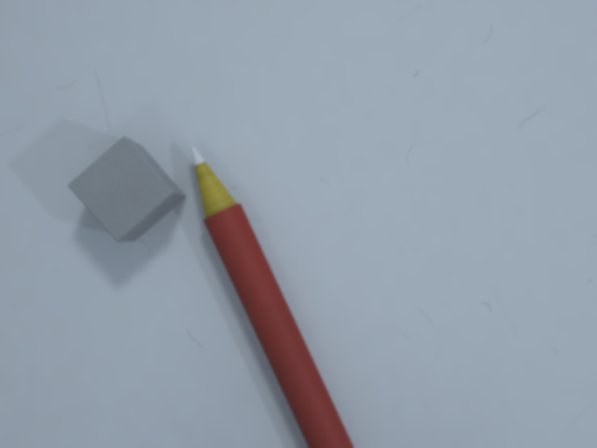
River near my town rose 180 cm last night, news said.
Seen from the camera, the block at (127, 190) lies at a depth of 19.9 cm.
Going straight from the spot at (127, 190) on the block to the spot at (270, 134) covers 5.3 cm.
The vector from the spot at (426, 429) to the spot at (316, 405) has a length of 4.2 cm.
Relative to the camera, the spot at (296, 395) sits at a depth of 20.8 cm.
